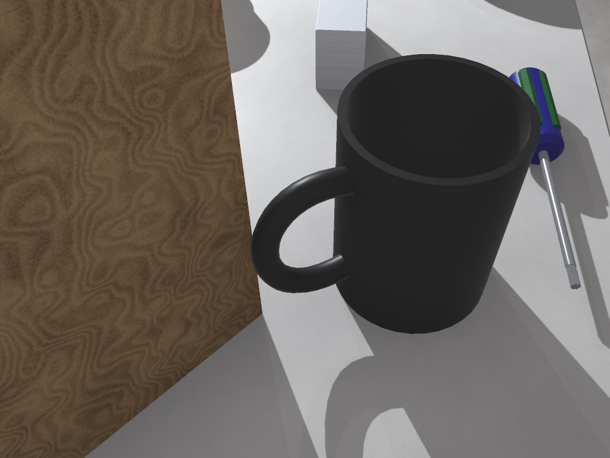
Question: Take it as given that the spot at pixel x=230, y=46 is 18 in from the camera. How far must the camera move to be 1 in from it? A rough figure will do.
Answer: 17 in

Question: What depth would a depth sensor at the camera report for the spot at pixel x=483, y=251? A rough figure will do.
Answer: 10 in

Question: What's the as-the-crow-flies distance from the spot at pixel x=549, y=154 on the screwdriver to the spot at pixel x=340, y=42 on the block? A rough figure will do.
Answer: 6 in

